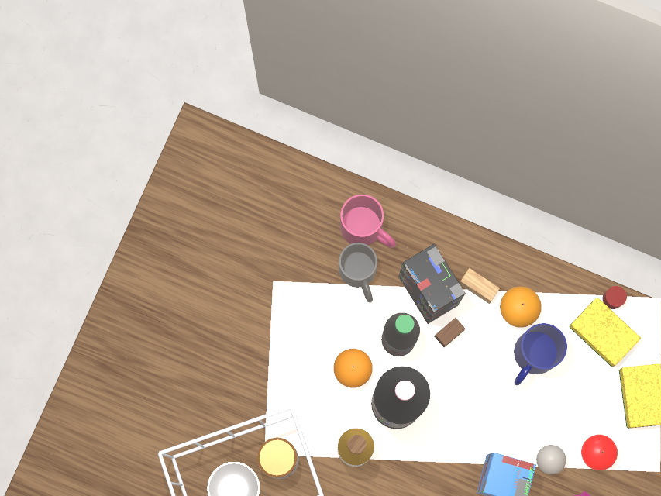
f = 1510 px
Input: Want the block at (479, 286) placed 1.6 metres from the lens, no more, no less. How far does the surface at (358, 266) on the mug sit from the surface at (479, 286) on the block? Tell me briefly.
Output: 0.22 metres
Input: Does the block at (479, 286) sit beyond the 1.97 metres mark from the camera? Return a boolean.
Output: true
